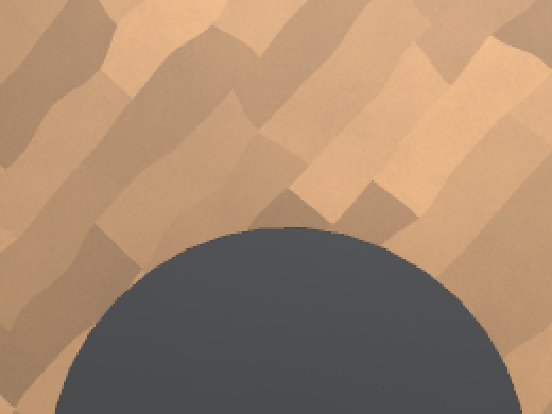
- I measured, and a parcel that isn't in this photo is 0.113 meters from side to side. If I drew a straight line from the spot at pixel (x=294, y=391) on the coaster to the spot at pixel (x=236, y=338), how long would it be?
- ~0.016 meters
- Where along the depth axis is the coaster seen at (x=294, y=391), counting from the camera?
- Around 0.15 meters.
